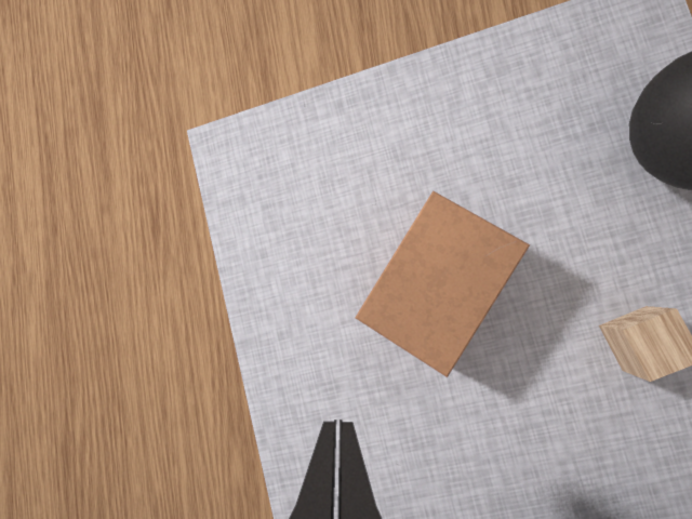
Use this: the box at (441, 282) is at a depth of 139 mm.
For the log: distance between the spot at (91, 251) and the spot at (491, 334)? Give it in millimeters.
182
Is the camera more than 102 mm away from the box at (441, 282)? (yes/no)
Yes.
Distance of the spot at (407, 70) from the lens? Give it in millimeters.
173
